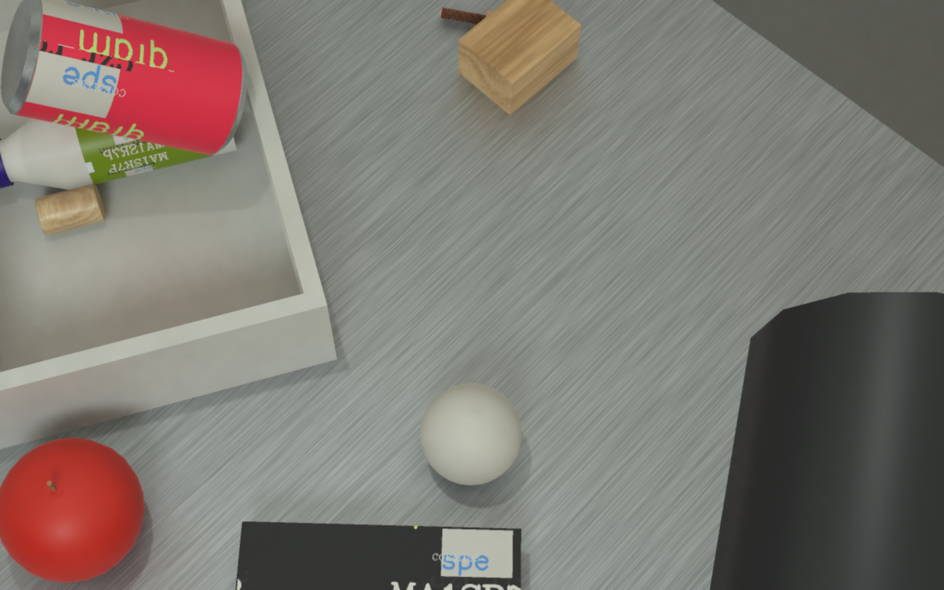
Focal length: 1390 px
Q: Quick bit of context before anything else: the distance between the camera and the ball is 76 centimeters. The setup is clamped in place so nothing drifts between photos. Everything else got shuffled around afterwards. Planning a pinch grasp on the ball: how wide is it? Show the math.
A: Depth ≈ 76.0 cm (given)
Edge pixels: (435, 469), (506, 398)
Size in pixels = √((506 − 435)² + (469 − 398)²) = 100 px
Physical size = depth × size in pixels ÷ focal length = 76.0 × 100 ÷ 1390 = 5.5 cm
